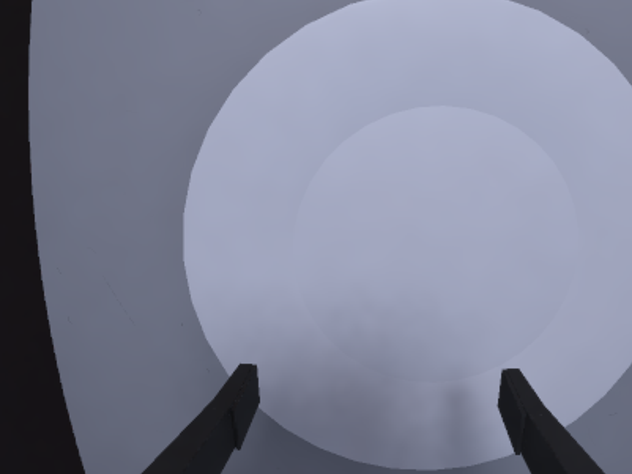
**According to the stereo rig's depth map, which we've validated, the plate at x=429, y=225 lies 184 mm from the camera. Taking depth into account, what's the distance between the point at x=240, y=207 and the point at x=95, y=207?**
65 mm

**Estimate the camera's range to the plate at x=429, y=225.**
184 mm

